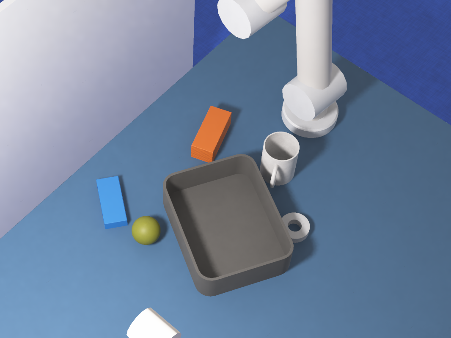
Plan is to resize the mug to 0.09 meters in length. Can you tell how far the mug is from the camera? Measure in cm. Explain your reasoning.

True span: about 12.8 cm
Edge pixels: (275, 185), (283, 132)
Span in the image = sqrt((283 - 275)^2 + (185 - 132)^2) = 54 px
Focal length: about 920 px
Distance from the camera = focal length * true span / span in the image = 920 * 12.8 / 54 = 218.1 cm
